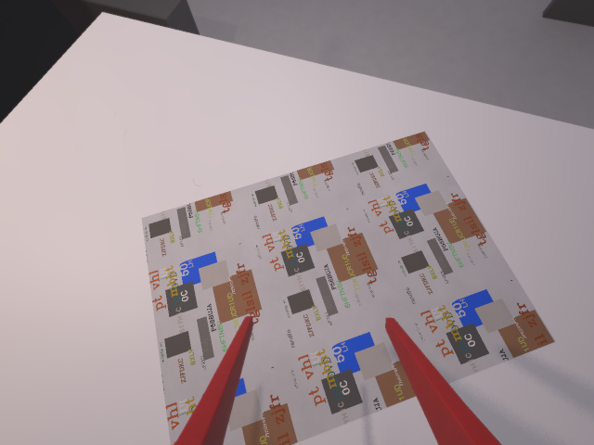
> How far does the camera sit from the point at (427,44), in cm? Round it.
~146 cm
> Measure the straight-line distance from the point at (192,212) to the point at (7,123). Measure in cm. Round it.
~25 cm
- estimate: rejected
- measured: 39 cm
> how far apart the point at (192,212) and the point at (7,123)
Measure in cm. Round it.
39 cm
